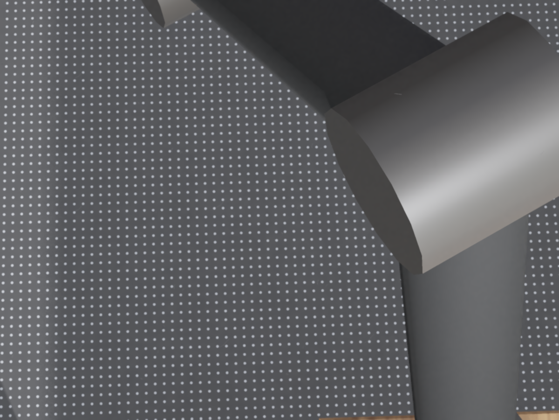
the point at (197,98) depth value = 1.934 metres.
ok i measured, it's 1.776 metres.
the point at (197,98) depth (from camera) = 1.776 metres.
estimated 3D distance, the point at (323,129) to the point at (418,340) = 1.217 metres.
